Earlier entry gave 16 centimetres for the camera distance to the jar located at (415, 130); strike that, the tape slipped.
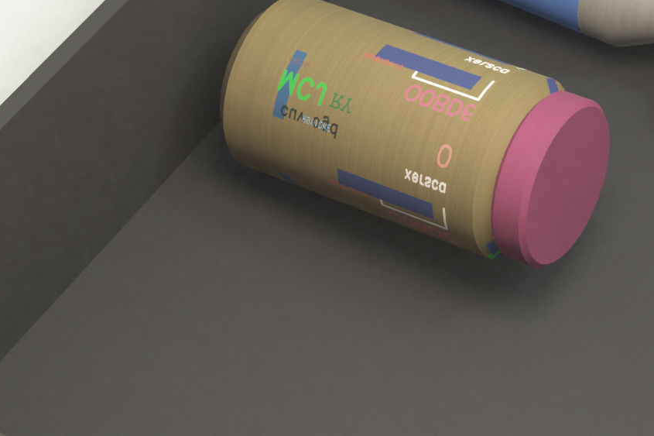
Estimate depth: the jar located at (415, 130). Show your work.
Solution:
Real span ≈ 7.0 cm
Edges: (380, 216), (446, 42)
Span in pixels = √((446 - 380)² + (216 - 42)²) = 186 px
Focal length ≈ 2840 px
Distance from the camera = focal length × real span / span in pixels = 2840 × 7.0 / 186 = 106.9 cm
